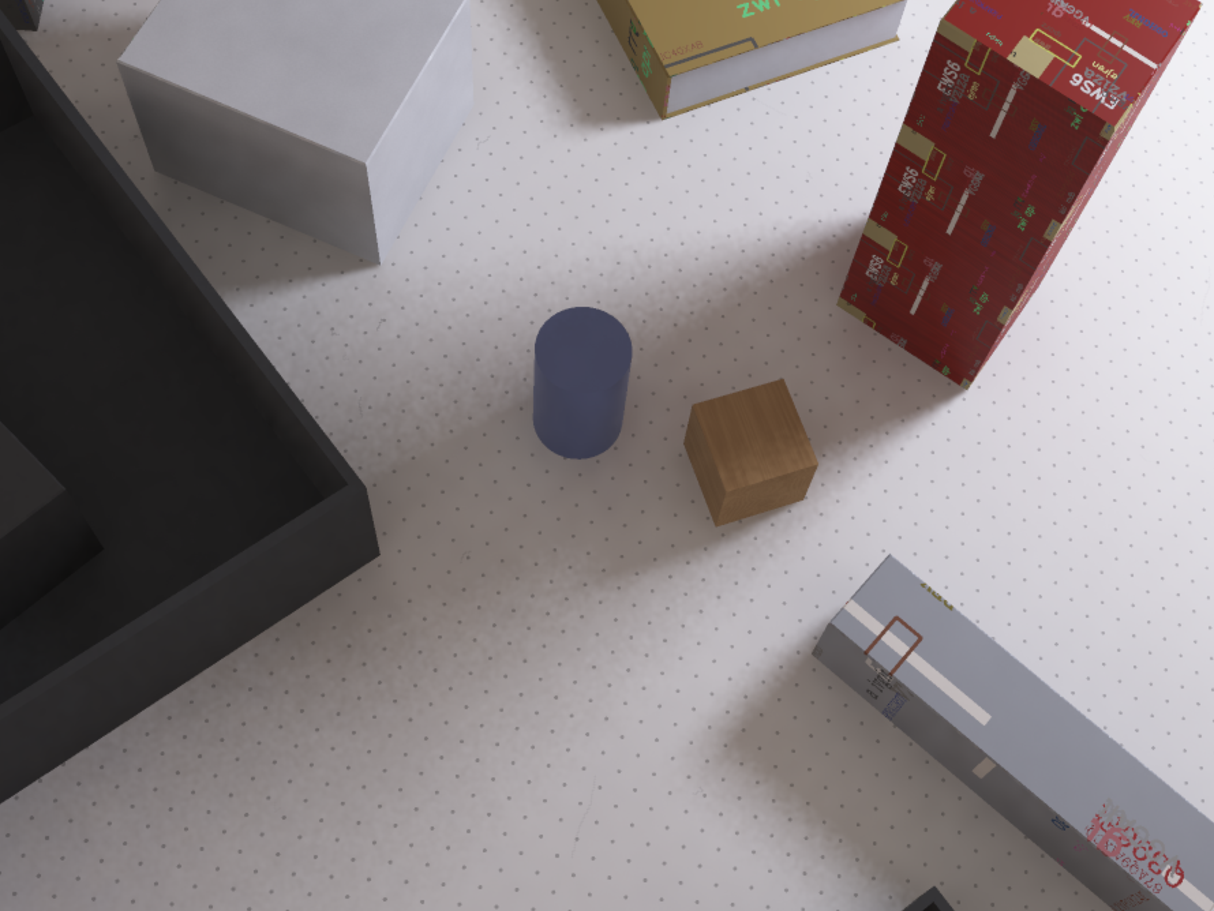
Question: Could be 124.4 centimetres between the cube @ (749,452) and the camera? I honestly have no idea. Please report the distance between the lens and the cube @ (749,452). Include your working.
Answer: True size ≈ 5.1 cm
Opposite edges: (693, 469), (805, 434)
Size in the image = √((805 − 693)² + (469 − 434)²) = 117 px
Focal length ≈ 1720 px
Depth = focal length × true size ÷ size in the image = 1720 × 5.1 ÷ 117 = 75.0 cm
